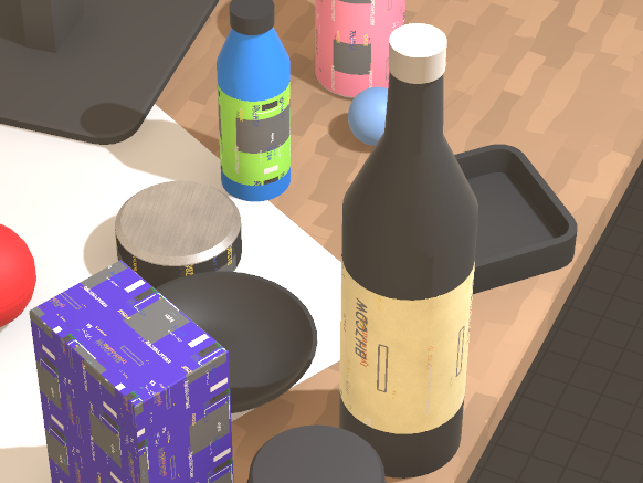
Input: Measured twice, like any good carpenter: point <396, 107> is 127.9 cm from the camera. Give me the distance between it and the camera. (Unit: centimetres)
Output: 127.9 centimetres
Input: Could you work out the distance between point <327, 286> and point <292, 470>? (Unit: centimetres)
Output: about 33.1 centimetres
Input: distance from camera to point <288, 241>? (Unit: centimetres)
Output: about 166.3 centimetres
